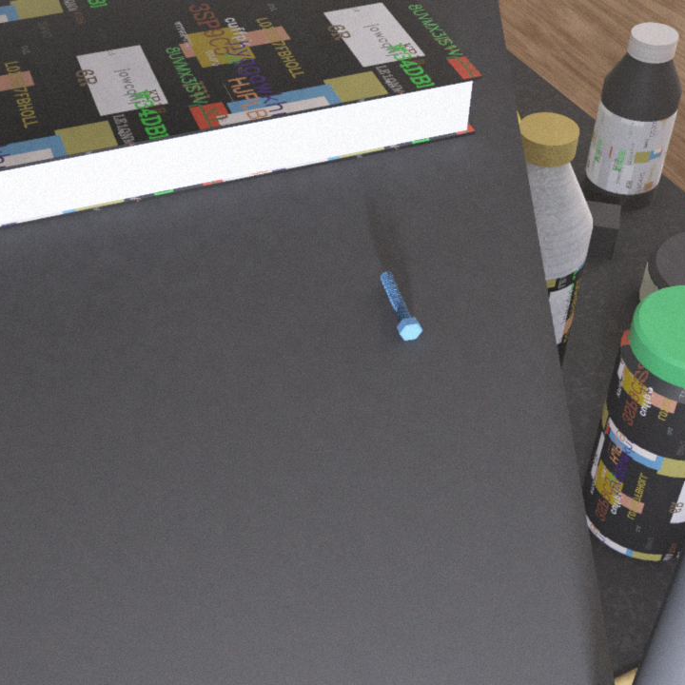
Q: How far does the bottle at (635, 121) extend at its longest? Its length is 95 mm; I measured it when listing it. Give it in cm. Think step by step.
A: Actual size ~ 9.5 cm, as given
So the length is 9.5 cm.
